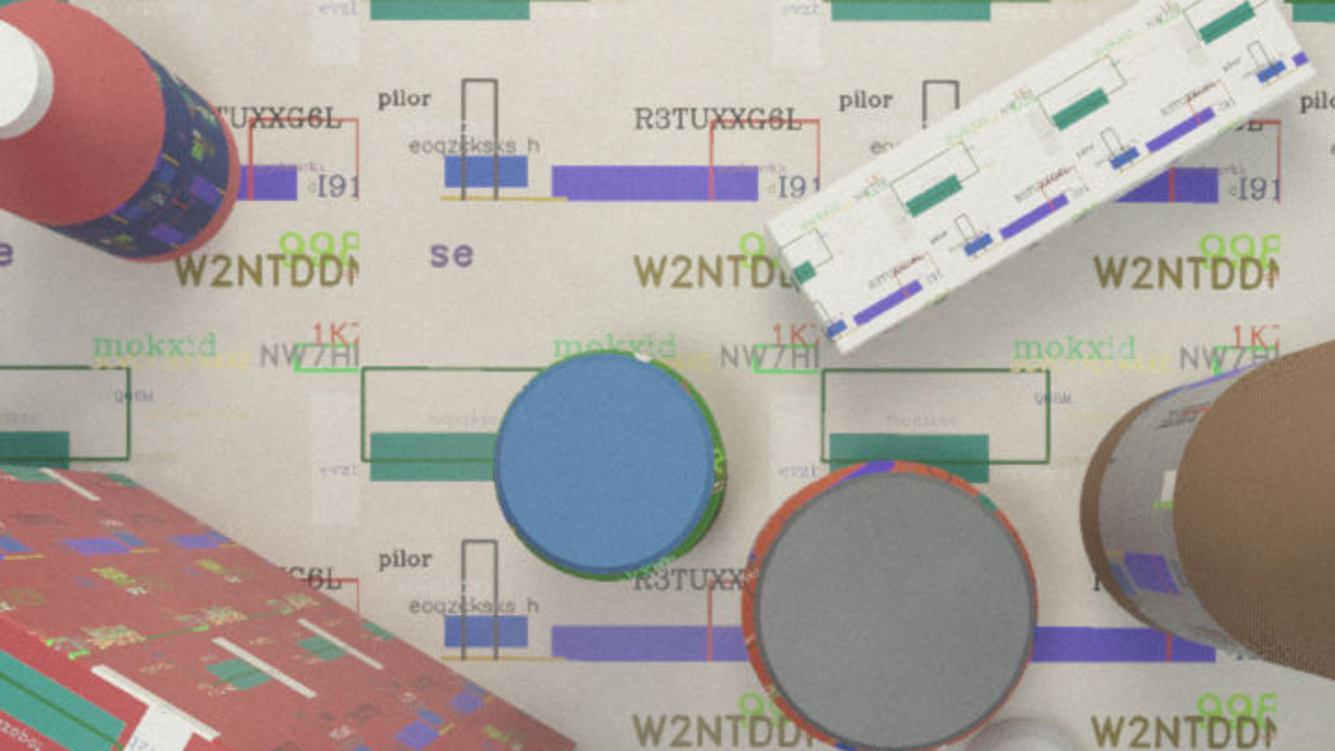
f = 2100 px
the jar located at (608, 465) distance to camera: 23in
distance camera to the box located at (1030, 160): 27in
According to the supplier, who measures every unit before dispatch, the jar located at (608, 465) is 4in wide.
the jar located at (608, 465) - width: 4in
